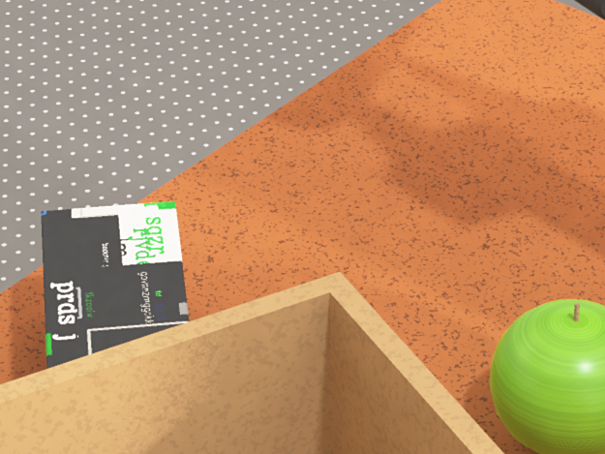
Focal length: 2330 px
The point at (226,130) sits 265.2 centimetres from the camera.
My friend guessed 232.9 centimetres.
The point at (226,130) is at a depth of 265.2 centimetres.
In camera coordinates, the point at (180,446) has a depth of 99.6 centimetres.
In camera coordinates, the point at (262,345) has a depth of 98.8 centimetres.
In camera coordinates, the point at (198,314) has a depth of 125.4 centimetres.
